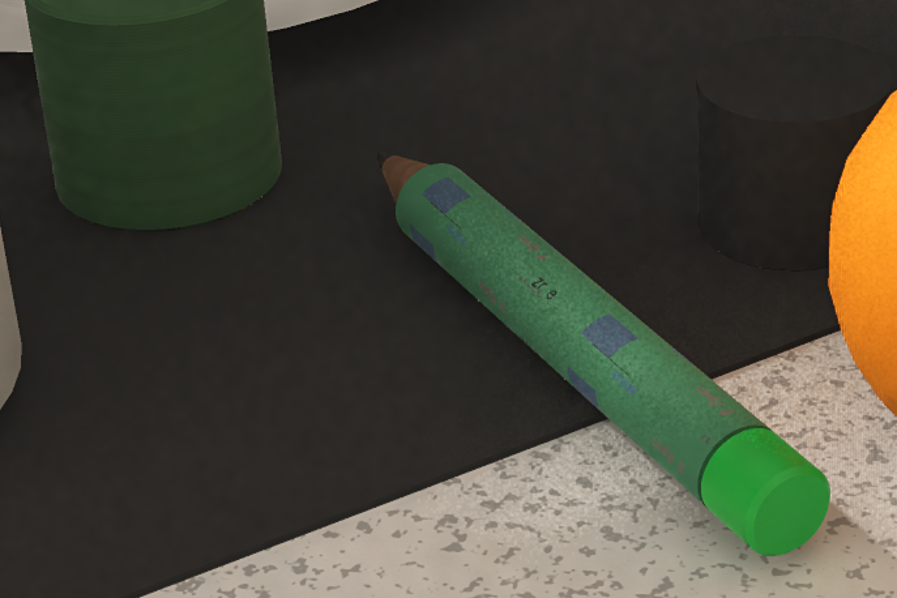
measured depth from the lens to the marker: 41.4 cm.
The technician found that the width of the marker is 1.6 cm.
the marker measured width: 1.6 cm.
